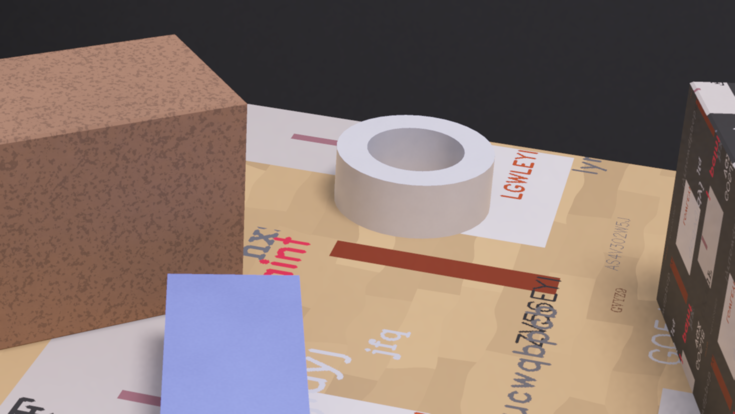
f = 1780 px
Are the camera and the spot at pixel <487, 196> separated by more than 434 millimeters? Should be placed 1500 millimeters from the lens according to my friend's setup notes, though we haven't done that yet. yes
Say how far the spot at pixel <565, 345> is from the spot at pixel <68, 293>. around 143 millimeters
